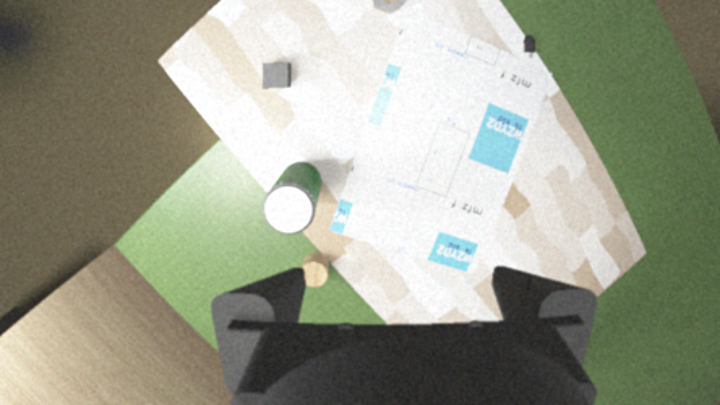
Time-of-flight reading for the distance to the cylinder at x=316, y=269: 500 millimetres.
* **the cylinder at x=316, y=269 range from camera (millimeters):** 500
